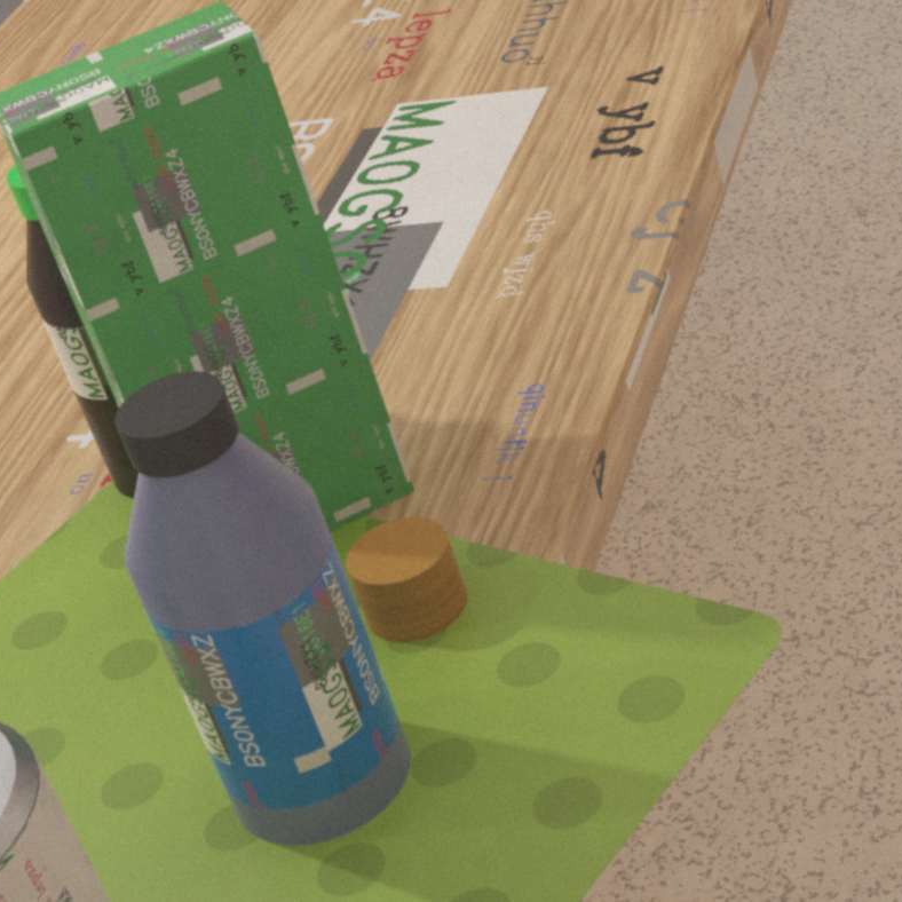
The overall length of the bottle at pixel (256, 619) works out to 0.144 metres.
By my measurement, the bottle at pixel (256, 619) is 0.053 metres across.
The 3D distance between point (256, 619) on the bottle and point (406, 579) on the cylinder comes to 0.102 metres.
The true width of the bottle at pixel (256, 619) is 0.053 metres.
